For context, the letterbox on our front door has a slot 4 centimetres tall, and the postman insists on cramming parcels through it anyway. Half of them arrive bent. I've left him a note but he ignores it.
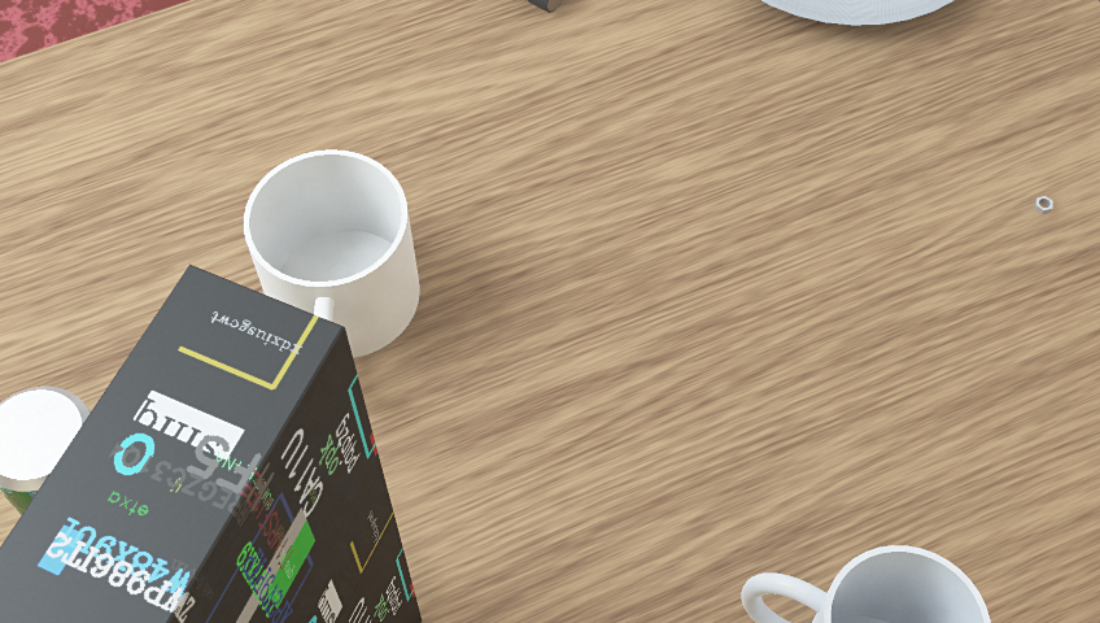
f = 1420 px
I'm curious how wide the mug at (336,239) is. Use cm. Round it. 9 centimetres.
